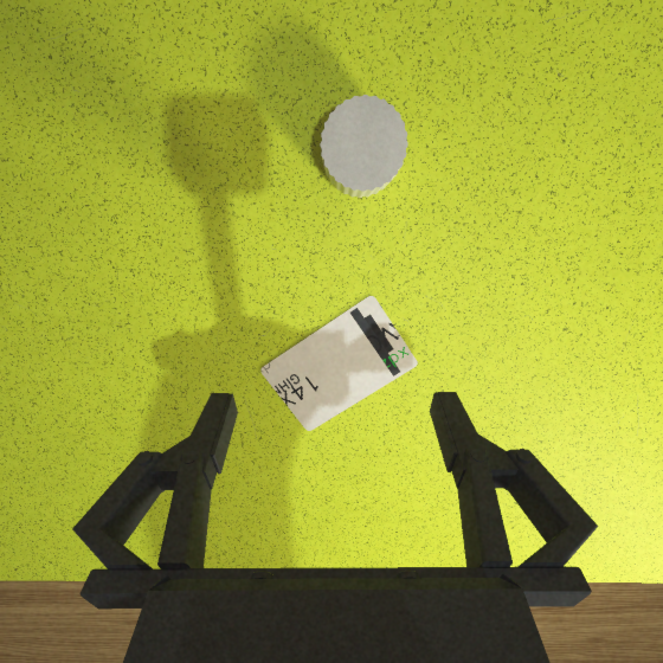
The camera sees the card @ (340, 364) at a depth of 21.6 cm.
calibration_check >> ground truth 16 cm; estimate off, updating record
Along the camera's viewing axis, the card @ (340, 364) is 16 cm out.
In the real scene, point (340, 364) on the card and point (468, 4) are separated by 14.6 cm, point to point.
